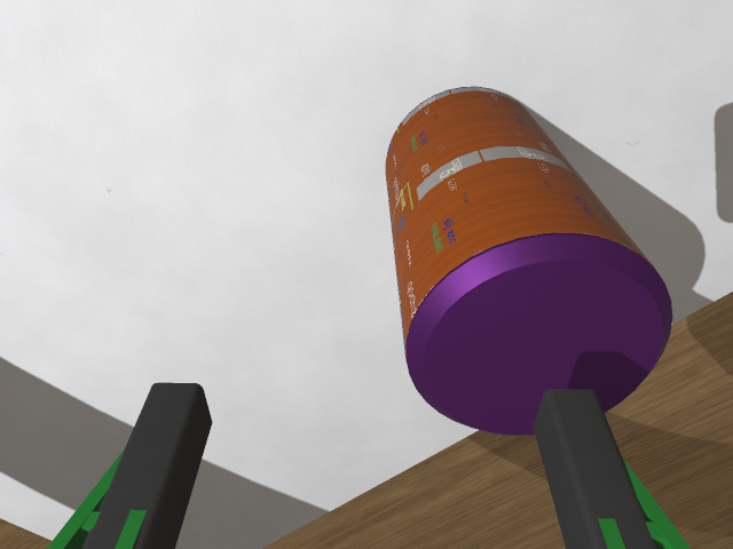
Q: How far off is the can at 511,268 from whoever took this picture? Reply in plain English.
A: Around 4.7 inches.
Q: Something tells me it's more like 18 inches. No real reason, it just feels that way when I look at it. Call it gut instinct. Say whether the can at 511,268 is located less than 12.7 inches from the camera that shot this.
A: yes
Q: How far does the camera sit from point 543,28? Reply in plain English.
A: Somewhere near 8.1 inches.
